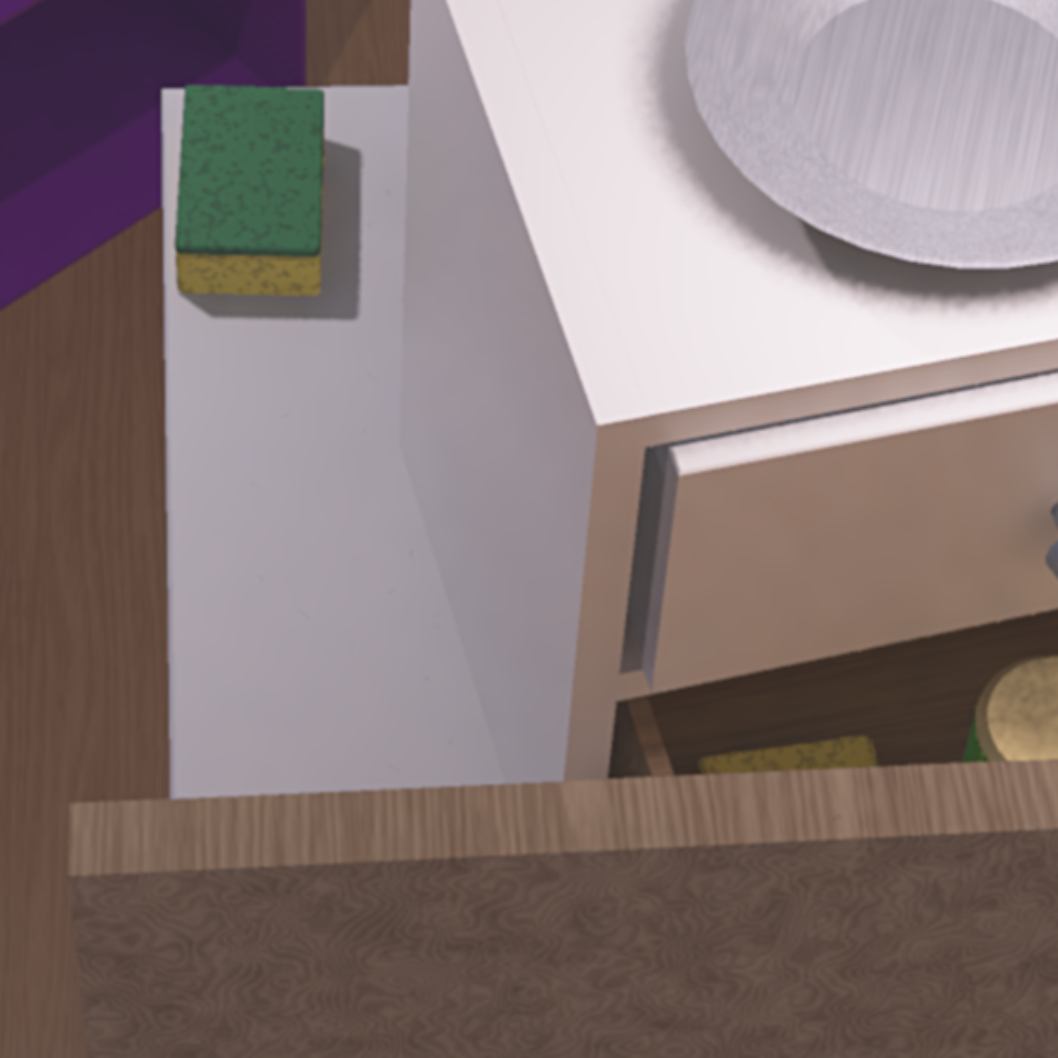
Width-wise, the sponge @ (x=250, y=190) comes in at 0.06 meters.
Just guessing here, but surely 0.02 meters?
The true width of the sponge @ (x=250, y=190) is 0.06 meters.
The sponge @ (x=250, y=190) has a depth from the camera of 1.62 meters.
